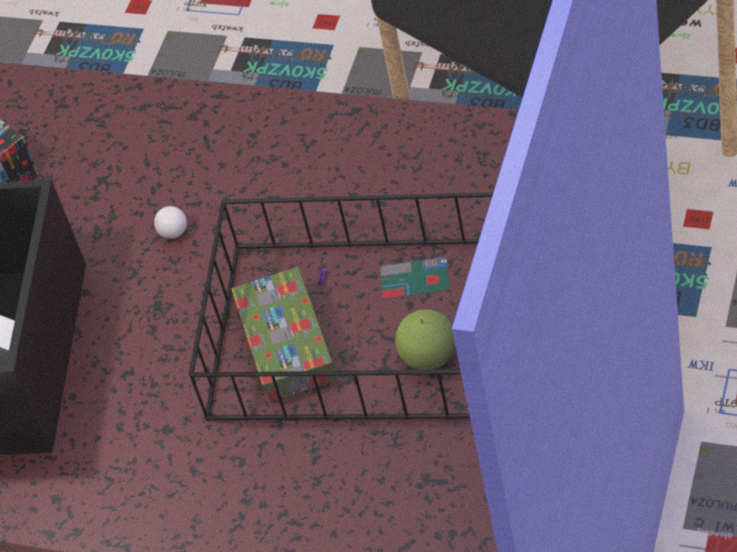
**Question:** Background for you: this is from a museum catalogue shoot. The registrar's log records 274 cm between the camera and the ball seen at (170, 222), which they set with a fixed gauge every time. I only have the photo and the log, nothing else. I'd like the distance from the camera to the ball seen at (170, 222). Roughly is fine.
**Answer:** It's 274 cm, as stated.

